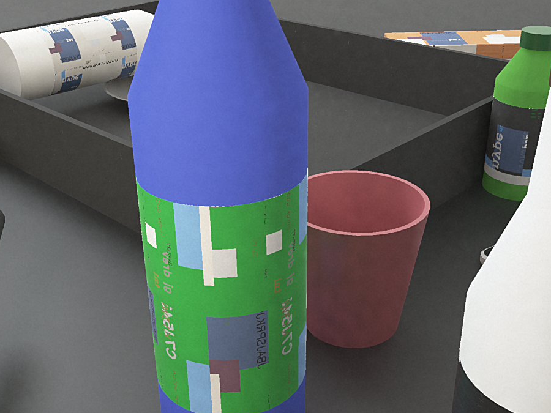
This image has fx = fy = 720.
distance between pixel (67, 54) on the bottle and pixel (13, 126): 0.138 m
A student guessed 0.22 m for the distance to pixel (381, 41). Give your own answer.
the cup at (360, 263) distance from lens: 0.404 m
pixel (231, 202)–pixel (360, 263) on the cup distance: 0.141 m
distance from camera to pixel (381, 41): 0.829 m
